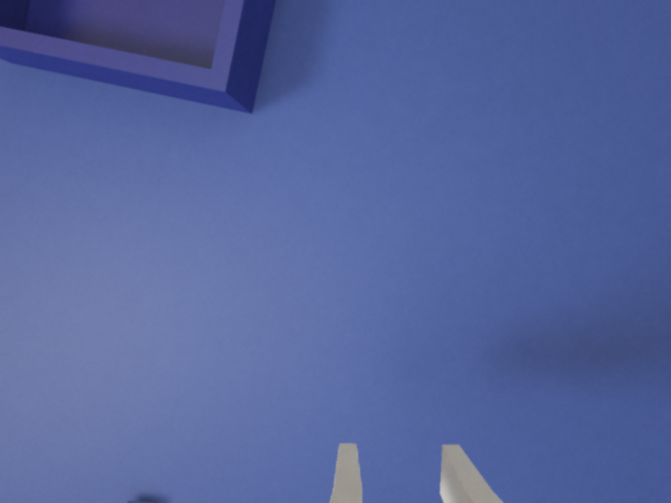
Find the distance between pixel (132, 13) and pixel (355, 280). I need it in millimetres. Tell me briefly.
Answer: The straight-line distance between pixel (132, 13) and pixel (355, 280) is 144 millimeters.
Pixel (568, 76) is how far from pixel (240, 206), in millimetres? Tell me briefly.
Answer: The Euclidean distance from pixel (240, 206) to pixel (568, 76) measures 139 millimeters.
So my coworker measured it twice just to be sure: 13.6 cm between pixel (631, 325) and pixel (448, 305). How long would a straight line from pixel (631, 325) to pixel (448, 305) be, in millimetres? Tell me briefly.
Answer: Measured point to point, pixel (631, 325) and pixel (448, 305) are 136 millimeters apart.
